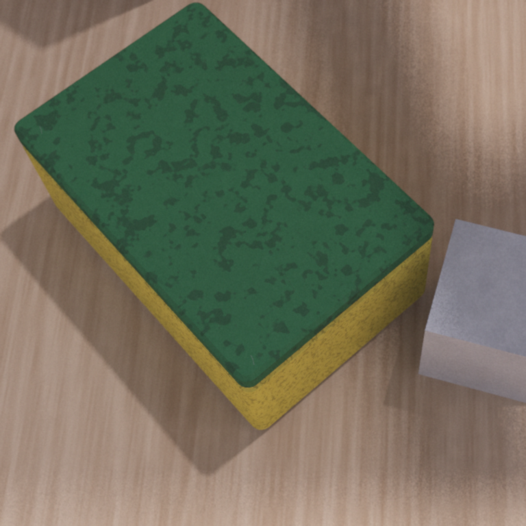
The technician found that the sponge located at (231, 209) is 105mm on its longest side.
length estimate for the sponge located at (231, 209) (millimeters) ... 105
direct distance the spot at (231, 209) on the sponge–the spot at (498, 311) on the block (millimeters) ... 72
